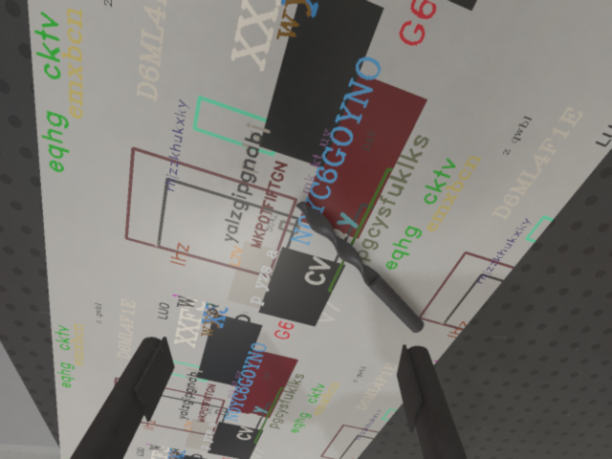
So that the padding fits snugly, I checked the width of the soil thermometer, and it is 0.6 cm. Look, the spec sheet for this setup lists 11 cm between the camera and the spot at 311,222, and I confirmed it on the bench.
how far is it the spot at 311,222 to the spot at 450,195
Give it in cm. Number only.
4.8

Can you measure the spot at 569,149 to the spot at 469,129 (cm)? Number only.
3.3

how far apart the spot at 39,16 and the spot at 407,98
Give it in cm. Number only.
10.2

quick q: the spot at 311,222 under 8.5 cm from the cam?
No.

